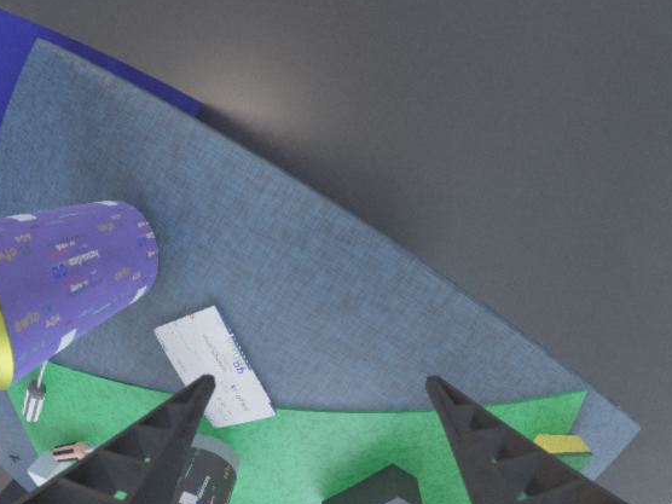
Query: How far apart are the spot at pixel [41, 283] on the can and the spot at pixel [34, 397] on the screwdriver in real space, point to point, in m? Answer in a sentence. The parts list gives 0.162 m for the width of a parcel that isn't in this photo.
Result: They're about 0.235 m apart.
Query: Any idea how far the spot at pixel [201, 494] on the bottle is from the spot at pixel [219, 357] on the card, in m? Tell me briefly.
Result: 0.095 m
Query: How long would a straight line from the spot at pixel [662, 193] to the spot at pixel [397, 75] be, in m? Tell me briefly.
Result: About 1.069 m apart.
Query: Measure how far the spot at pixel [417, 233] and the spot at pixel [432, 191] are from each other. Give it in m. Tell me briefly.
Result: About 0.113 m, straight-line.
